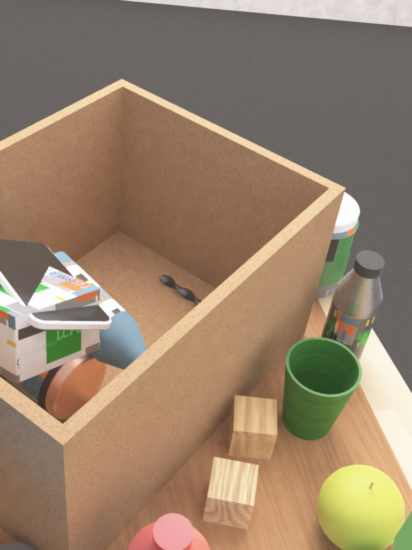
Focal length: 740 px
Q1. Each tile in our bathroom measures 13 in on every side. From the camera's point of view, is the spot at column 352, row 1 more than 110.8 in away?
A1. Yes.

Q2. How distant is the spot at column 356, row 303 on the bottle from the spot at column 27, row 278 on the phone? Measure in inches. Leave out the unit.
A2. 13.5

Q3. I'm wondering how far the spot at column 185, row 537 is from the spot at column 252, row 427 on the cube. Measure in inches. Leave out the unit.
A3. 8.2

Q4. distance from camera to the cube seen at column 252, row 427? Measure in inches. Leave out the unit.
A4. 29.2

